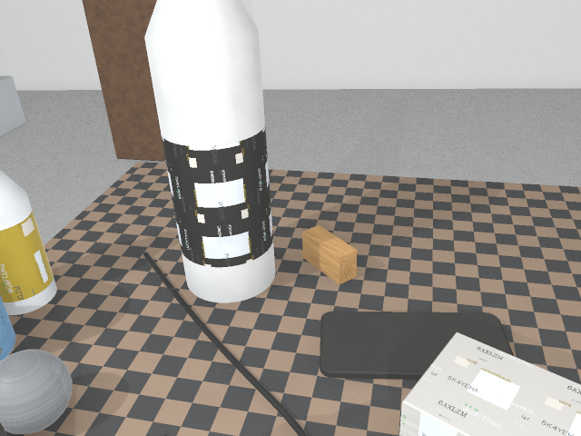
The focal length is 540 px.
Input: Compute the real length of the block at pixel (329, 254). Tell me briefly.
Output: It measures roughly 0.067 m.
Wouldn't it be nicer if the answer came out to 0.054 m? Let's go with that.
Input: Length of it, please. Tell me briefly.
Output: Estimated 0.067 m.
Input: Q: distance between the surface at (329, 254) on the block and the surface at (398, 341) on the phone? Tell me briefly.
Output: Estimated: 0.112 m.
